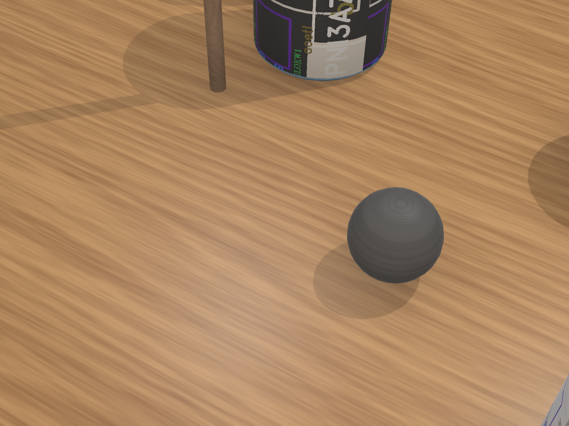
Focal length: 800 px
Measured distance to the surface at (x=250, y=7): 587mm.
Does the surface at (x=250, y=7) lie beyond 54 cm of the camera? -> yes
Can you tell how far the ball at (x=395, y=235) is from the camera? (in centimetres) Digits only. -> 38.7
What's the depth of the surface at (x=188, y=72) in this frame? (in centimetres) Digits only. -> 53.6
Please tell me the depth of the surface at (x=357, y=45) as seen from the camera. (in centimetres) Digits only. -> 51
